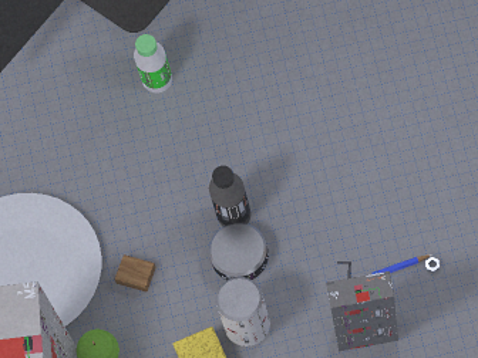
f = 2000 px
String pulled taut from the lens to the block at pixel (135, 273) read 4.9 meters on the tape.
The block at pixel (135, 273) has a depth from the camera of 4.9 meters.
